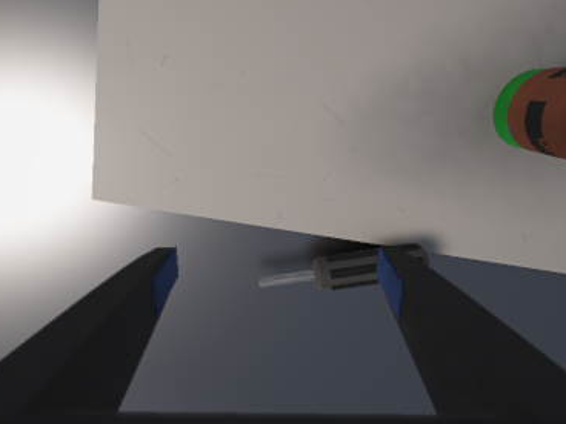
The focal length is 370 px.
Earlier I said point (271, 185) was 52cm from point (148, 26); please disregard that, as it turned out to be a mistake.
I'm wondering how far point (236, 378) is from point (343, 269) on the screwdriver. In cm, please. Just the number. 14.2
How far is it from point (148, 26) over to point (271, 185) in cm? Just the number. 12.7
